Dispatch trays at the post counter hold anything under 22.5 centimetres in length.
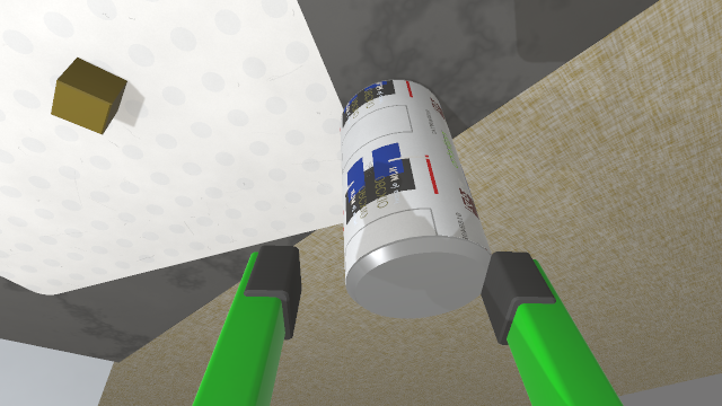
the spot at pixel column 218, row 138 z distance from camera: 24.8 centimetres
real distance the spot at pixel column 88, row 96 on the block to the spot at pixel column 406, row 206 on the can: 17.3 centimetres
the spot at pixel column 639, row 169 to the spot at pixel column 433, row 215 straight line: 137.8 centimetres
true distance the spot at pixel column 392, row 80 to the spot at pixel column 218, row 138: 11.9 centimetres
